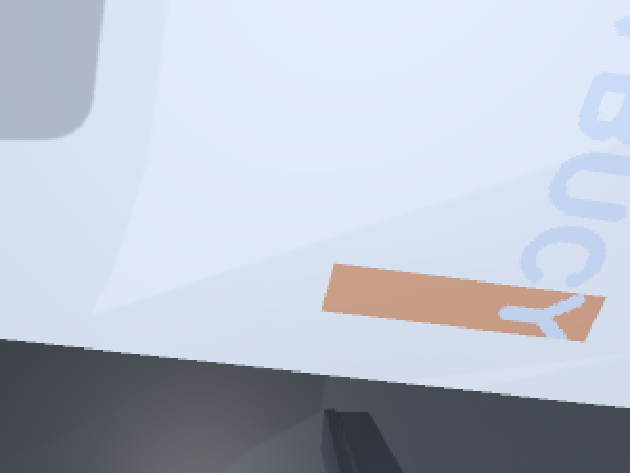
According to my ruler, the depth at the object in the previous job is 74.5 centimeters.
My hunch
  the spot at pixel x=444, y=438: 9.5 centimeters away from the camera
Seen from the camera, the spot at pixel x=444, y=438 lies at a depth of 13.3 centimeters.
